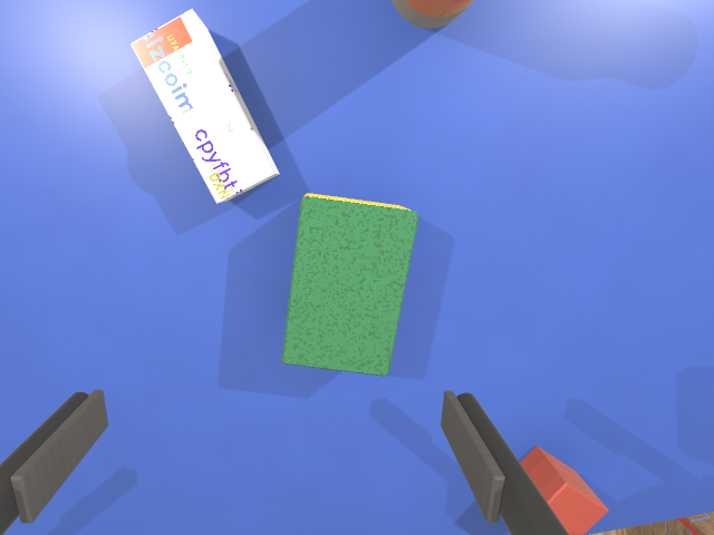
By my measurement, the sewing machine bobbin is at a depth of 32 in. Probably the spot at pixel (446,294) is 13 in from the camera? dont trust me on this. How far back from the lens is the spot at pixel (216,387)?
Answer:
Around 9.6 in.
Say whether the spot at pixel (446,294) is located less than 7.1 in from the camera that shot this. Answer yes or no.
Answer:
no
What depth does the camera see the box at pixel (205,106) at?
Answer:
About 7.1 in from the camera.
